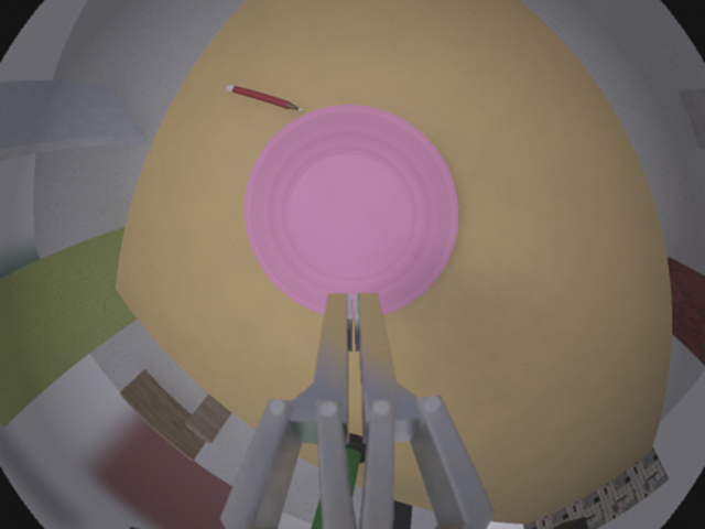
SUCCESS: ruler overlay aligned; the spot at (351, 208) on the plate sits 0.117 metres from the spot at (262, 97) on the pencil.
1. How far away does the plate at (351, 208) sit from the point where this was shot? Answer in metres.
0.183
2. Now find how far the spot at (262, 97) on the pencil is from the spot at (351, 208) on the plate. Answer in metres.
0.117
